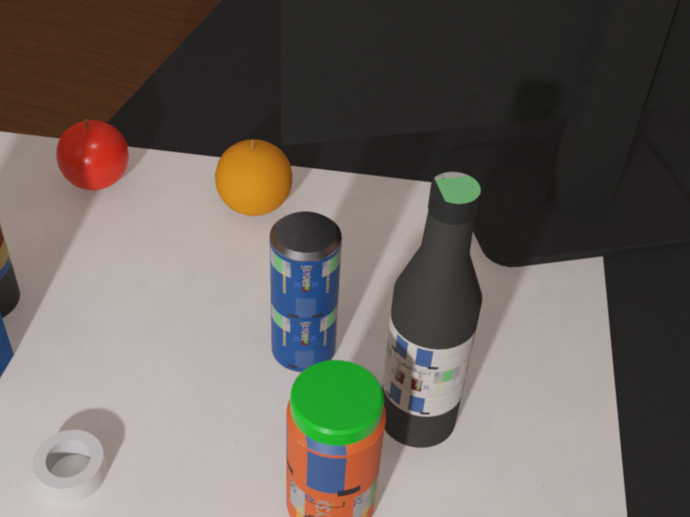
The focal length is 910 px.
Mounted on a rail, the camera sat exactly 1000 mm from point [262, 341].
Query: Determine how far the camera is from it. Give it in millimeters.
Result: 1000 mm.
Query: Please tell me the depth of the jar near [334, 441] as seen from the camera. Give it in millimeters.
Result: 722 mm.
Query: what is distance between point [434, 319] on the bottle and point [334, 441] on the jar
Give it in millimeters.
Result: 139 mm.
